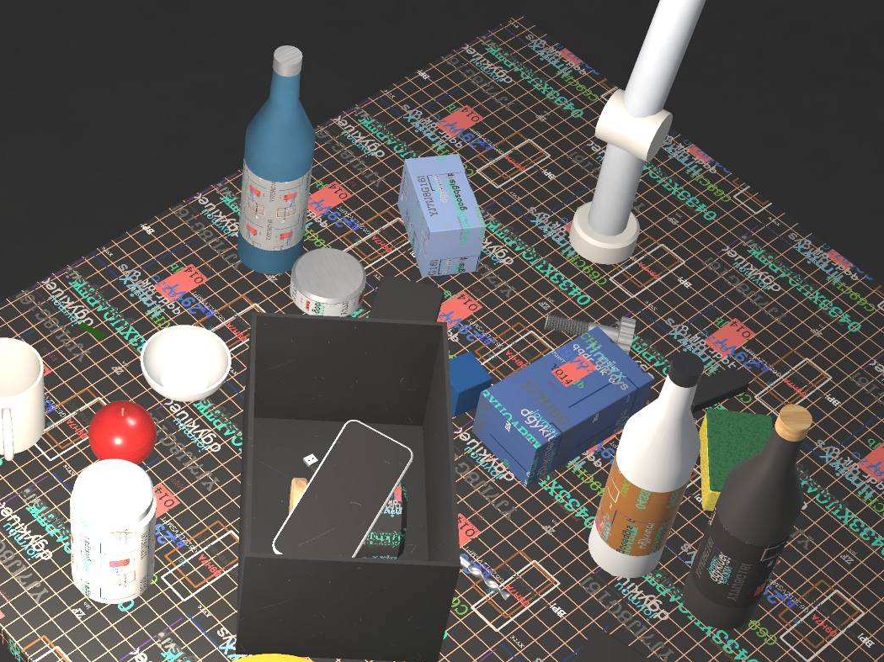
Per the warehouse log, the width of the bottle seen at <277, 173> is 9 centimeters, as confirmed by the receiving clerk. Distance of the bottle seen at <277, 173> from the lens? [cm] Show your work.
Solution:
Real size: about 9.0 cm (as stated)
Endpoints: (244, 156), (311, 162)
Apparent size = sqrt((311 - 244)^2 + (162 - 156)^2) = 67 px
Focal length: about 2020 px
Distance = focal length * real size / apparent size = 2020 * 9.0 / 67 = 271.3 cm
